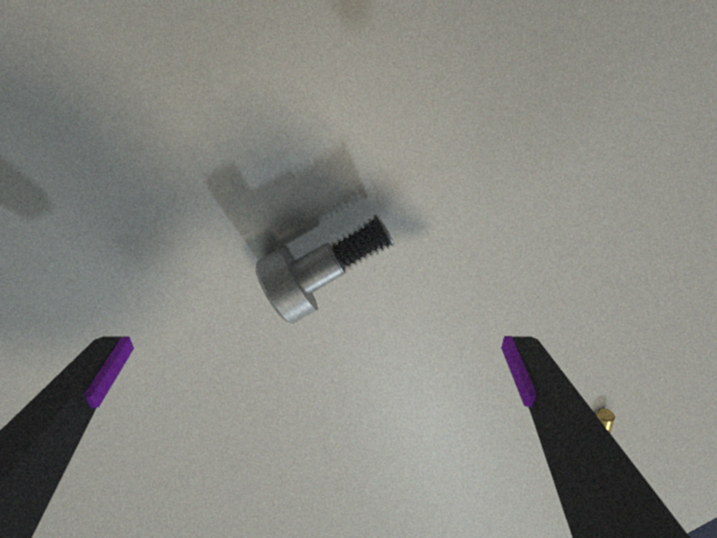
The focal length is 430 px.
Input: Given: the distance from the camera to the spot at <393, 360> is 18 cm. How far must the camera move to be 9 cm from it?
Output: Going by the figure you gave, it's 9 cm.
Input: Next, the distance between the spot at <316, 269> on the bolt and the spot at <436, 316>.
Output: It comes to 7 cm.
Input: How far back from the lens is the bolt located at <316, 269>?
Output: Depth: 13 cm.
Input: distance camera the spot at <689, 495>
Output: It's 37 cm away.
